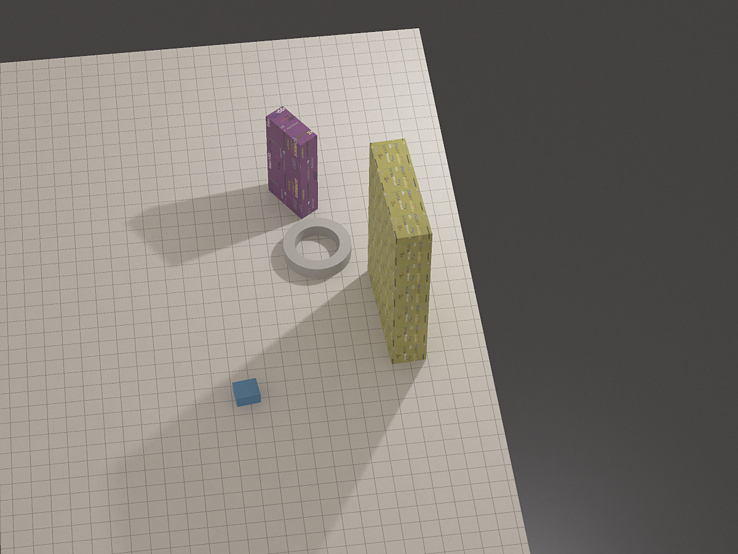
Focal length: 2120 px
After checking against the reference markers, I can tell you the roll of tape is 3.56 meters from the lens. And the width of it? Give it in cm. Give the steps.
Depth = 356.0 cm (your figure)
Edges: (283, 248), (350, 248)
Span in pixels = 350 - 283 = 67 px
Actual span = depth * span in pixels / focal length = 356.0 * 67 / 2120 = 11.3 cm
